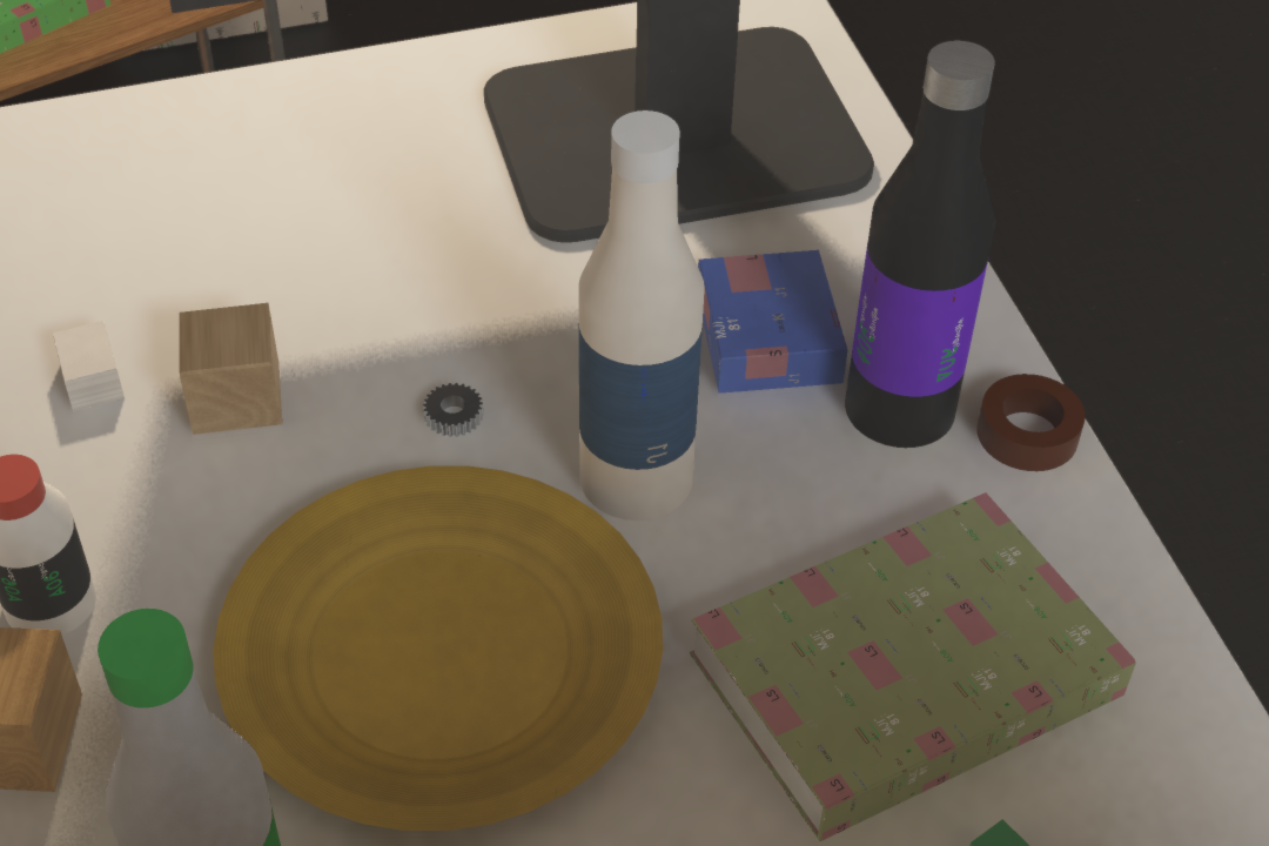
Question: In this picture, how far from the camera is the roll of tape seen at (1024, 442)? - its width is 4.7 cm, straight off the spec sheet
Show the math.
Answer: Physical span ≈ 4.7 cm (from the question)
Edges: (980, 409), (1080, 435)
Span in the image = √((1080 − 980)² + (435 − 409)²) = 103 px
Focal length ≈ 1870 px
Depth = focal length × physical span ÷ span in the image = 1870 × 4.7 ÷ 103 = 85.3 cm
